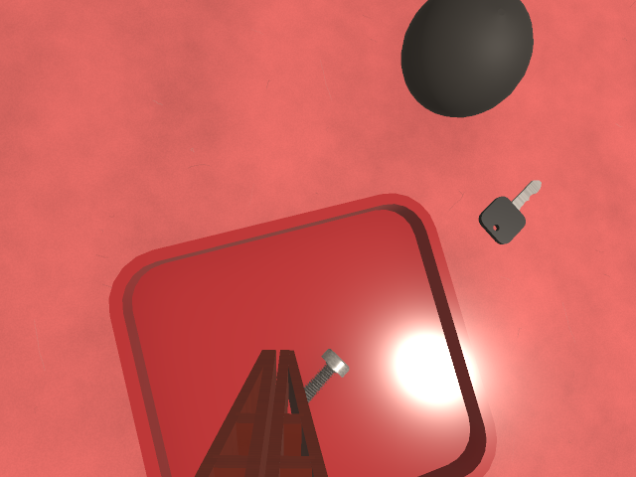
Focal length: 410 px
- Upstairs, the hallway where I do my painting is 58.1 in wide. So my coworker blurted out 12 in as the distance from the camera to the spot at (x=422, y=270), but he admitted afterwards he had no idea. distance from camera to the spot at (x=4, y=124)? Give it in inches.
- 8.2 in from the camera.
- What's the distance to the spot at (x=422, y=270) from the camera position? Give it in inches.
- Depth: 9.2 in.
